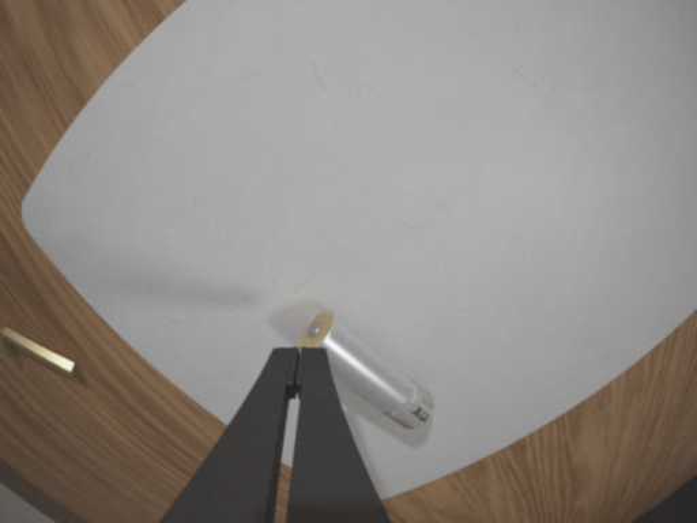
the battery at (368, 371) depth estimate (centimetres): 13
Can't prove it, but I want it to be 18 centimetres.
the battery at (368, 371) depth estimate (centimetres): 13
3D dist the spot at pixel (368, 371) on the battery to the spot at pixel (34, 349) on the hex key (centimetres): 18
